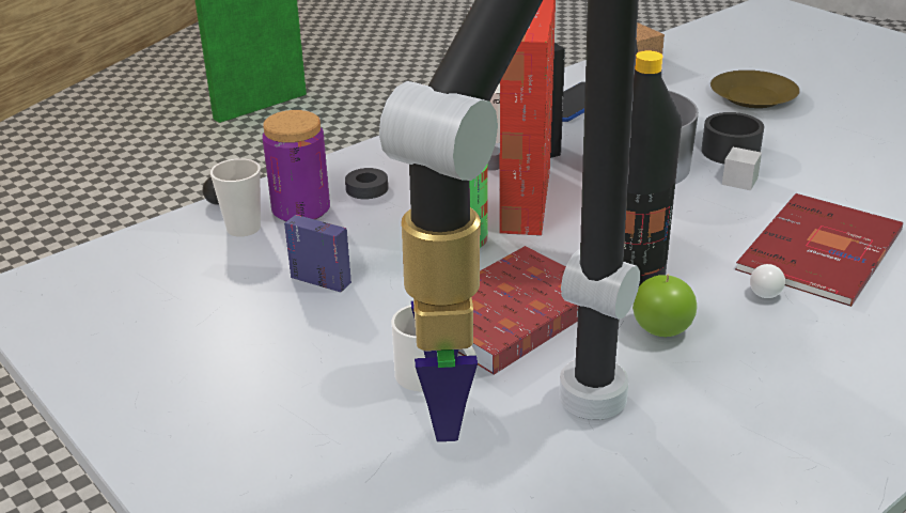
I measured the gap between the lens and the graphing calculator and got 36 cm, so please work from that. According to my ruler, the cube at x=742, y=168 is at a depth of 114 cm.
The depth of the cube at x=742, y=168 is 114 cm.
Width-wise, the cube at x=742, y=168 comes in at 4 cm.
